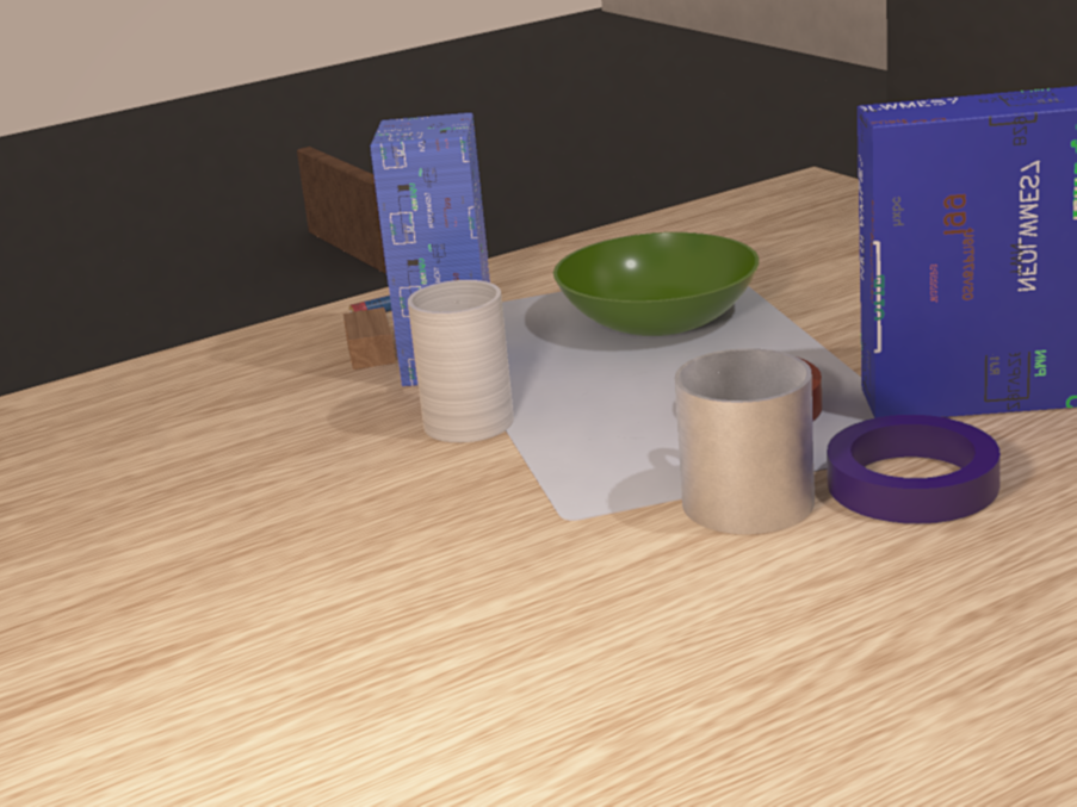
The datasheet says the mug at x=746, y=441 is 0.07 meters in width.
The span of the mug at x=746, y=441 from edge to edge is 0.07 meters.
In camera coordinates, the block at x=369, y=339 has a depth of 1.13 meters.
